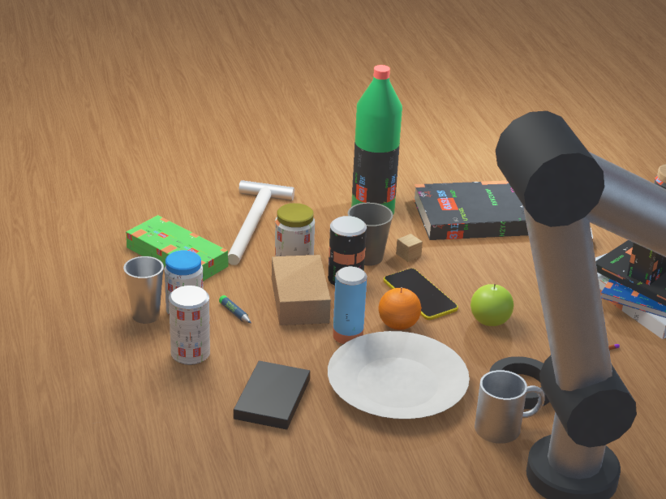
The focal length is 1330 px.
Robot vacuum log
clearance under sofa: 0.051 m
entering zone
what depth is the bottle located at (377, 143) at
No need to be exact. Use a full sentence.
The camera is separated from the bottle located at (377, 143) by 2.6 m.

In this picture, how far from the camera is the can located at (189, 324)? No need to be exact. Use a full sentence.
The camera is separated from the can located at (189, 324) by 2.2 m.

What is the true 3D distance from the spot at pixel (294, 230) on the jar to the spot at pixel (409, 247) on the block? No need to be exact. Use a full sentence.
The straight-line distance between the spot at pixel (294, 230) on the jar and the spot at pixel (409, 247) on the block is 0.2 m.

